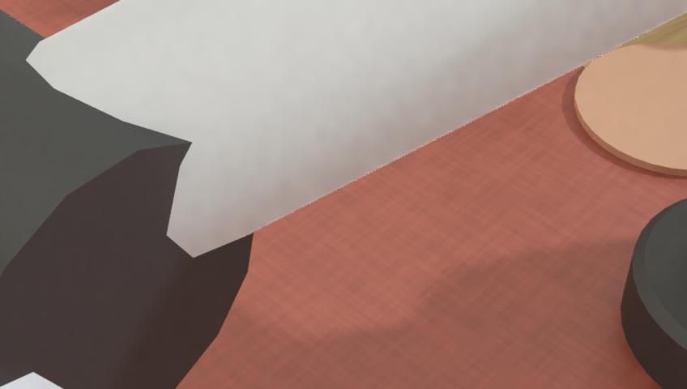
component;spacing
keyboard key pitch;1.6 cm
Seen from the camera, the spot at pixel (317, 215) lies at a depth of 52.5 cm.
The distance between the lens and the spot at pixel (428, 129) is 25.4 cm.
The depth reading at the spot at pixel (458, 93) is 24.7 cm.
